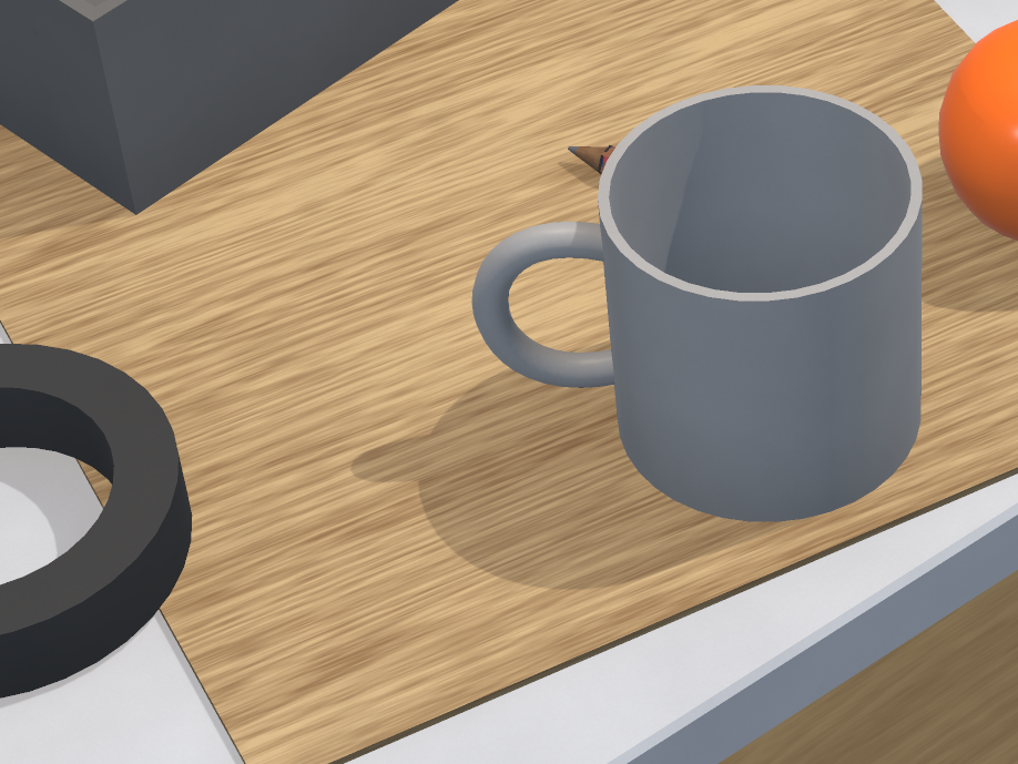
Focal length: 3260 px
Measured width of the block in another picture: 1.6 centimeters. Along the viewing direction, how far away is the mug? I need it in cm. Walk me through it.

Real size ≈ 11.5 cm
Opposite edges: (604, 168), (918, 426)
Apparent size = √((918 - 604)² + (426 - 168)²) = 406 px
Depth = focal length · real size / apparent size = 3260 · 11.5 / 406 = 92.3 cm
